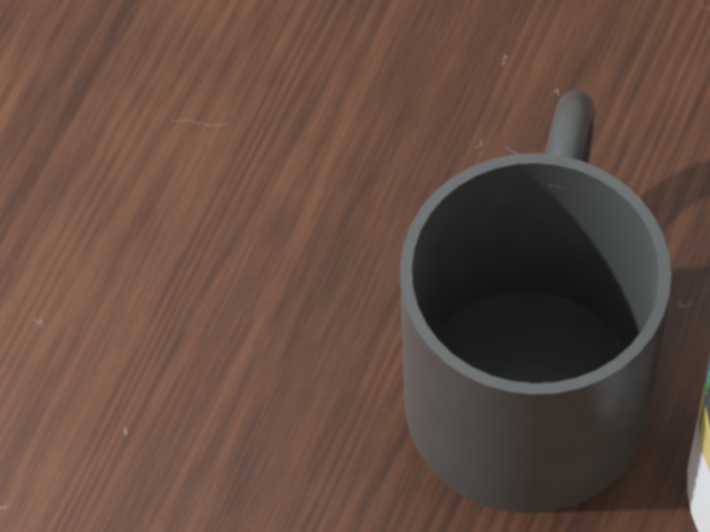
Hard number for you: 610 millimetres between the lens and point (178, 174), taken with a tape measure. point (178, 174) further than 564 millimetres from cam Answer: yes
